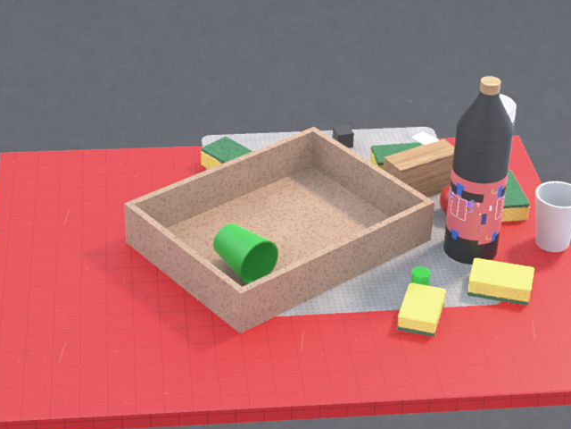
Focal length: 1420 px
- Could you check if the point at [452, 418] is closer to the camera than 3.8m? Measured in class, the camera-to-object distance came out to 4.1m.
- No.
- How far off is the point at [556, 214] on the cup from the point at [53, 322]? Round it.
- 1m.
